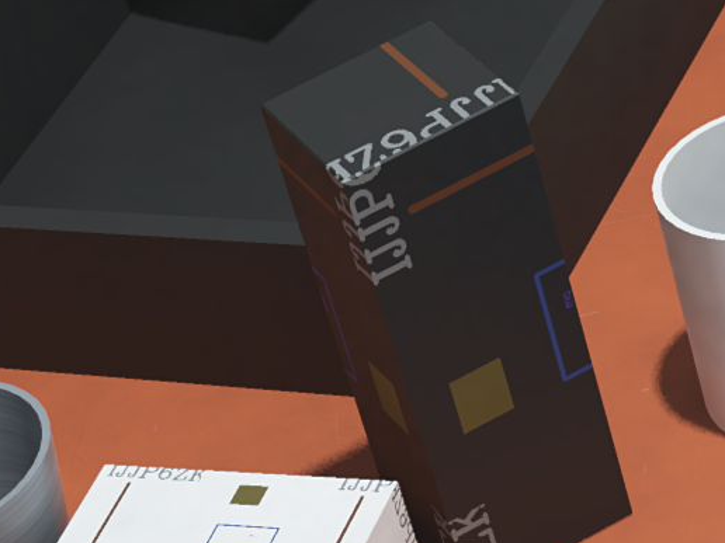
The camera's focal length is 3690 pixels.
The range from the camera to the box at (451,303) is 1.26 meters.
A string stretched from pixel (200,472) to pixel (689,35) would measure 0.37 meters.
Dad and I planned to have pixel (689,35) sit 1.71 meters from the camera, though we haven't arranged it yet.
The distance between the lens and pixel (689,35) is 1.56 meters.
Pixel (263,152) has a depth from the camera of 1.59 meters.
